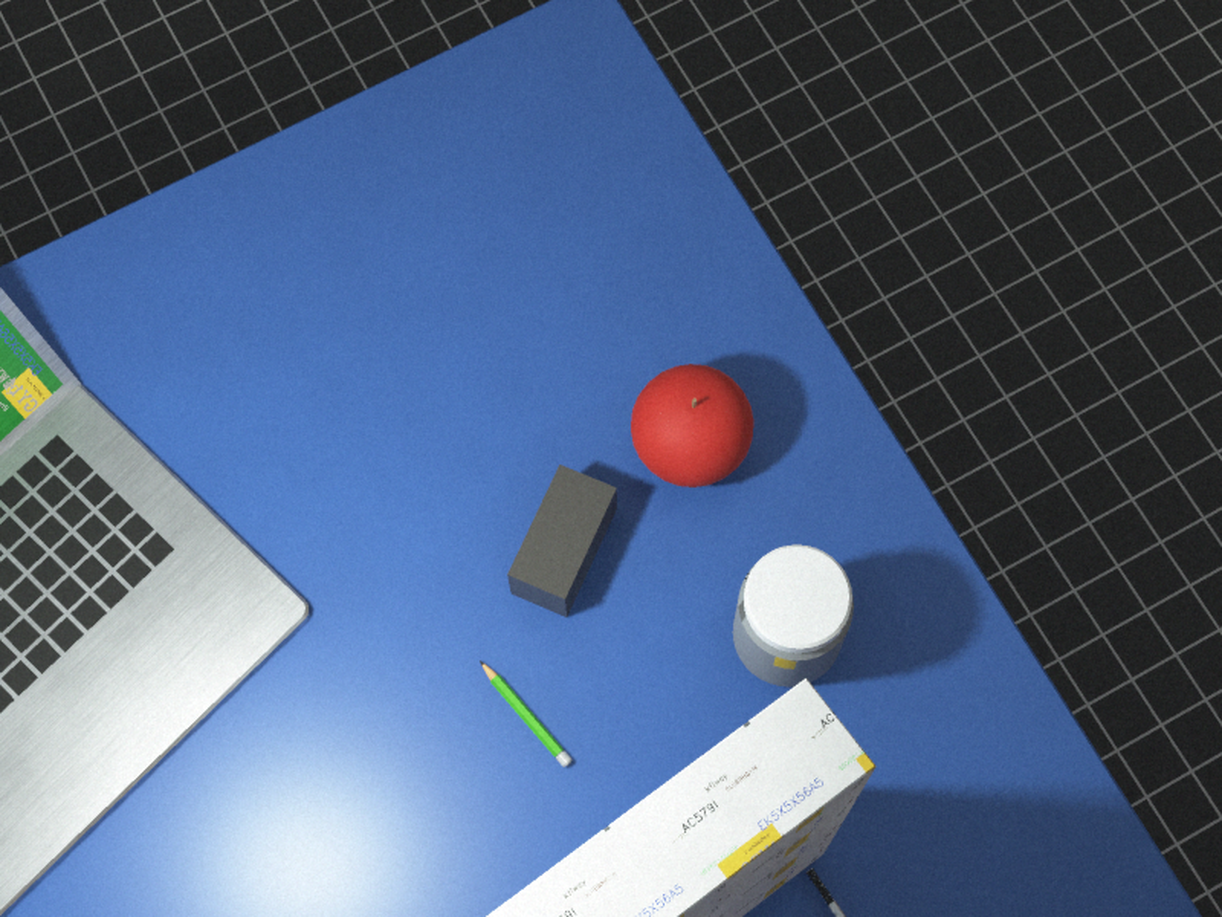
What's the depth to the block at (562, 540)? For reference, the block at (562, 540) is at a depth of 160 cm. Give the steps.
Distance from the camera ≈ 160.0 cm, as given
There's nothing to calculate: the depth is 160.0 cm.
